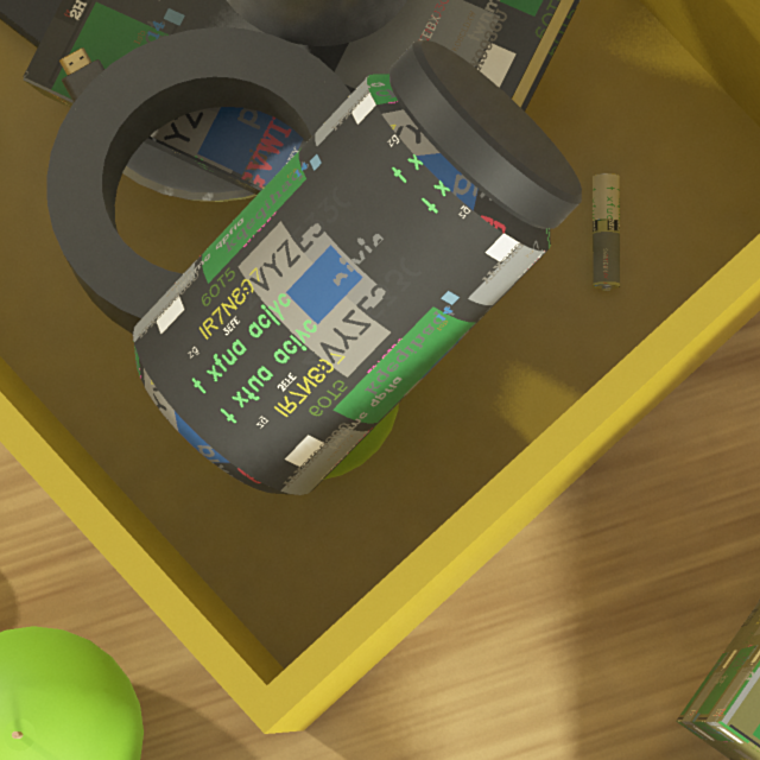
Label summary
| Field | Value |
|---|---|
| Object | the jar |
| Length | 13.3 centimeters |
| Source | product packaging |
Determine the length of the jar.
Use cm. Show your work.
Physical size = 13.3 cm (given)
There's nothing to calculate: the length is 13.3 cm.
